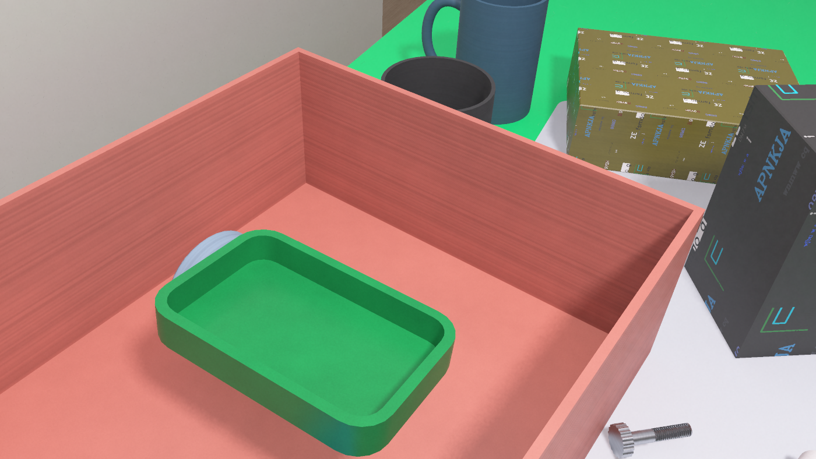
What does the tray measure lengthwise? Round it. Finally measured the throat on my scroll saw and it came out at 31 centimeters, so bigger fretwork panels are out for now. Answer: Somewhere around 14 centimeters.
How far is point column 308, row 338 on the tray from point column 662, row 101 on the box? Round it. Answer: Estimated: 40 centimeters.
